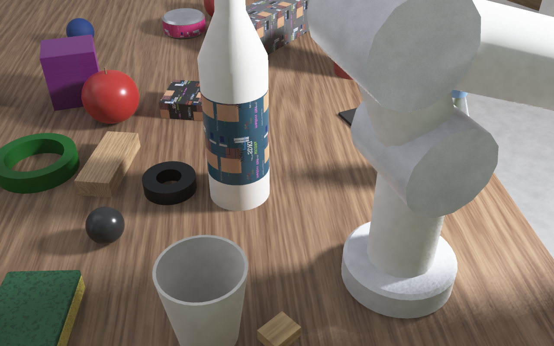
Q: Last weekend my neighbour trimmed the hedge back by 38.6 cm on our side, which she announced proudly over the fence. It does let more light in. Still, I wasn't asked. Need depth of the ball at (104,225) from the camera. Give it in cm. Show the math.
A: Physical size: about 4.1 cm
Edges: (85, 225), (124, 225)
Size in the image = 124 - 85 = 39 px
Focal length: about 550 px
Depth = focal length * physical size / size in the image = 550 * 4.1 / 39 = 57.8 cm
